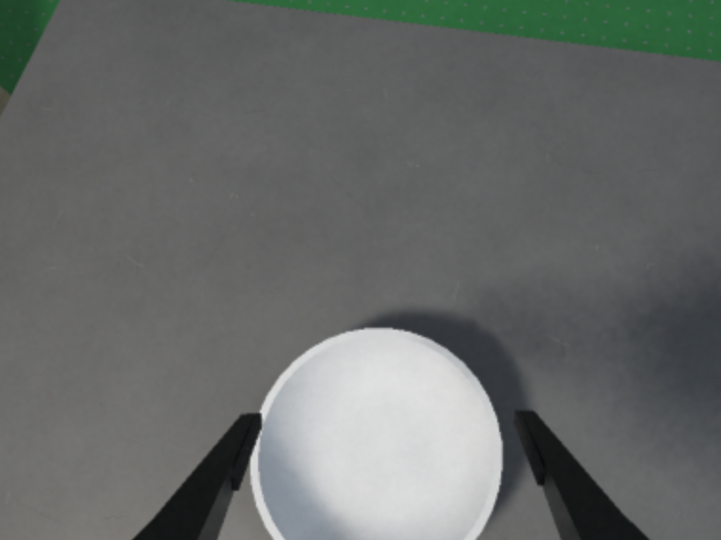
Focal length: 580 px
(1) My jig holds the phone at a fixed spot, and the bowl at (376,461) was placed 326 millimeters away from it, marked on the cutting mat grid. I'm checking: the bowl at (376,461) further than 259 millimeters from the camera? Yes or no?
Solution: yes
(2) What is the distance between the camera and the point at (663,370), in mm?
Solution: ~327 millimeters
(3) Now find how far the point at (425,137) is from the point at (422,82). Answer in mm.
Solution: ~46 millimeters
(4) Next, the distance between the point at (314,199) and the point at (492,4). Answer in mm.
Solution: ~1661 millimeters
